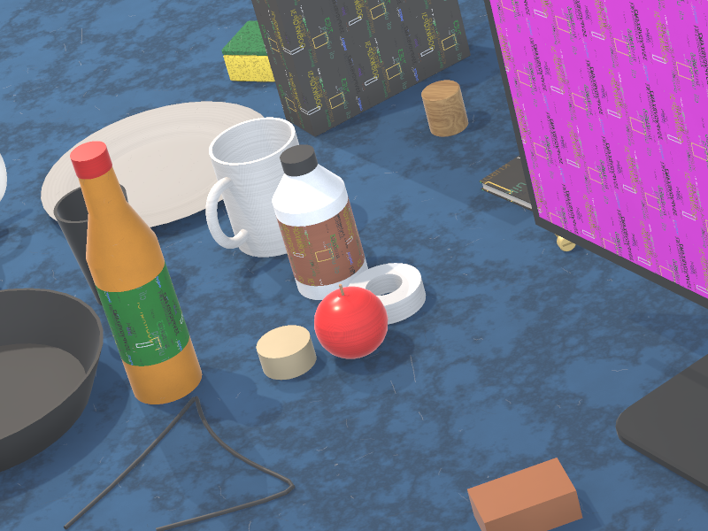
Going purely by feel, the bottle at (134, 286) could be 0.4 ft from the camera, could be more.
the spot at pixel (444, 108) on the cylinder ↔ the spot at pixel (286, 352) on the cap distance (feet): 1.2
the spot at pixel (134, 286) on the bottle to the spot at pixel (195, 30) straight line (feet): 2.3
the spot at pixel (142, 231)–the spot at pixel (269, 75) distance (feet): 1.7
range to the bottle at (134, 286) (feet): 6.3
